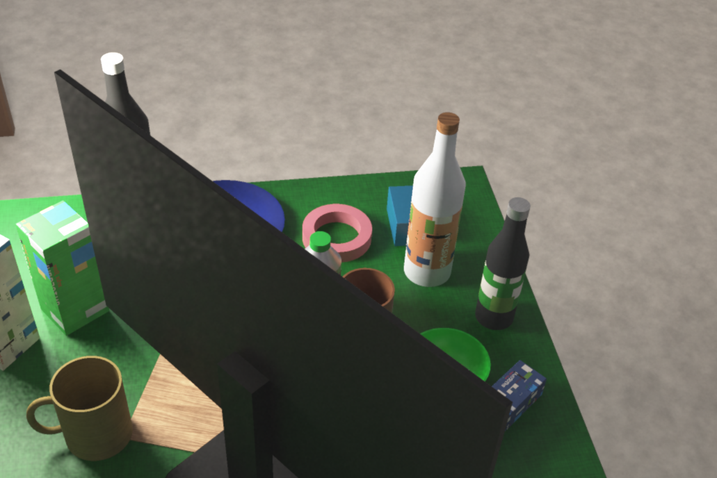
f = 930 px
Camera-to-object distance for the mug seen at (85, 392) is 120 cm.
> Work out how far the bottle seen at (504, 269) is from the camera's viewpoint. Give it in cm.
127.1 cm
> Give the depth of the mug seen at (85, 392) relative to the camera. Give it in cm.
120 cm
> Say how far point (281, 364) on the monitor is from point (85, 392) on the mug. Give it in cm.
40.9 cm
